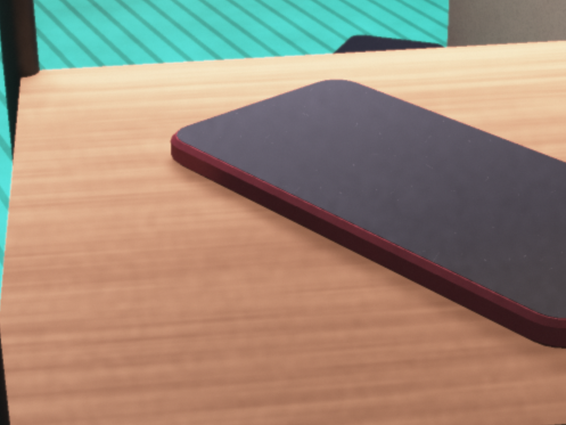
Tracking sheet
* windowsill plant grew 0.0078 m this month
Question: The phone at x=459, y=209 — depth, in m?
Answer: 0.39

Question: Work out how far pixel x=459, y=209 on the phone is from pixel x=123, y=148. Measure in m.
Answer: 0.12

